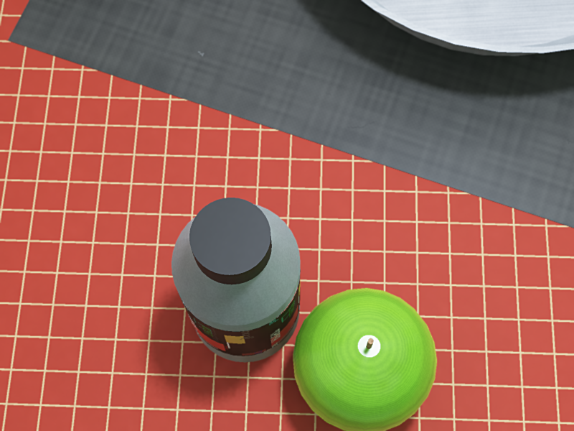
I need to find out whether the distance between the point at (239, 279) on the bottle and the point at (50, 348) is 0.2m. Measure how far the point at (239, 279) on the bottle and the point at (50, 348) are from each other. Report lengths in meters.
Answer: 0.14m
